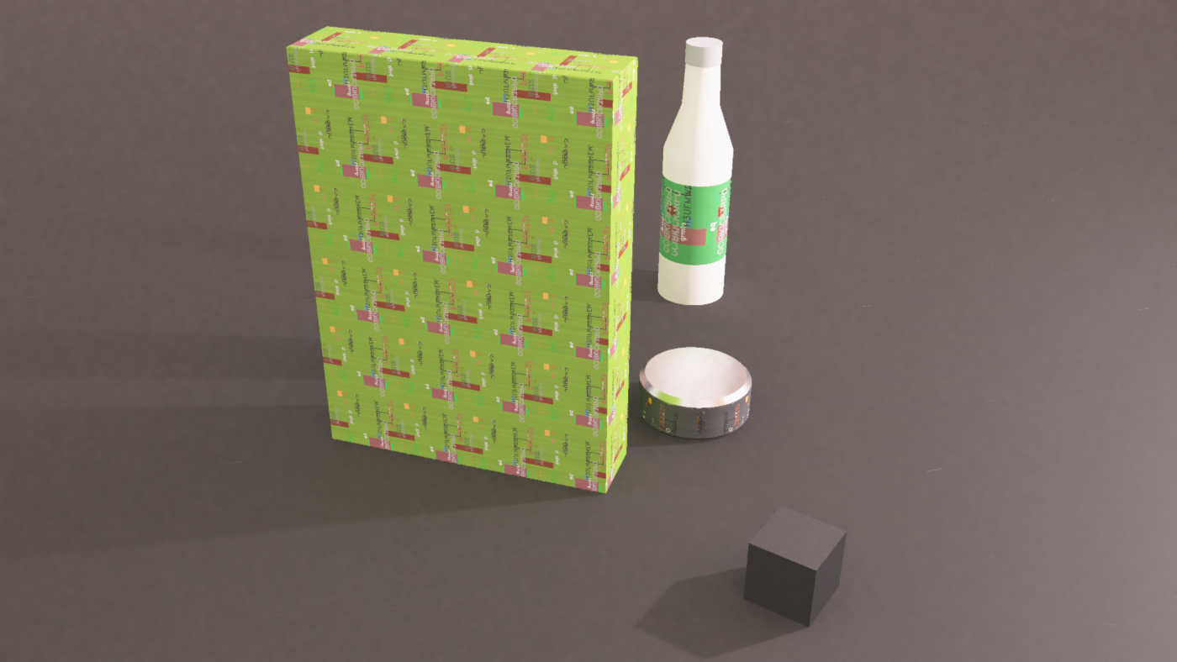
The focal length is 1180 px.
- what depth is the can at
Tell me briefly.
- Close to 87 cm.
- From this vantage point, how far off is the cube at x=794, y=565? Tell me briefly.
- Maybe 69.3 cm.
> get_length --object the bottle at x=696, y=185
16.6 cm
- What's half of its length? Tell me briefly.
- That would be 8.3 cm.
